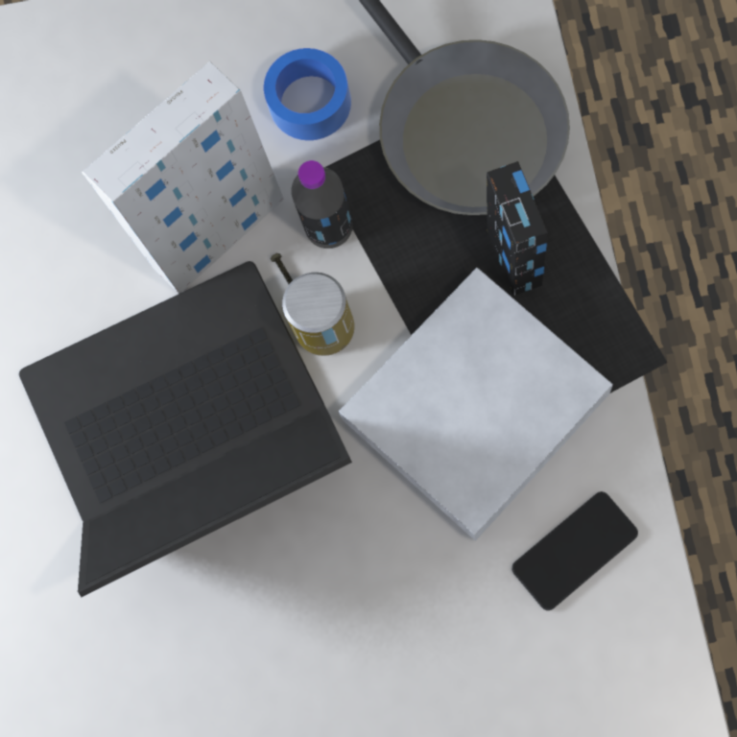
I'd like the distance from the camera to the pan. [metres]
about 1.74m
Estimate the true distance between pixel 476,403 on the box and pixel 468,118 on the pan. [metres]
about 0.39m
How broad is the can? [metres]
about 0.07m
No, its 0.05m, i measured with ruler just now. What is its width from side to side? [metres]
0.05m
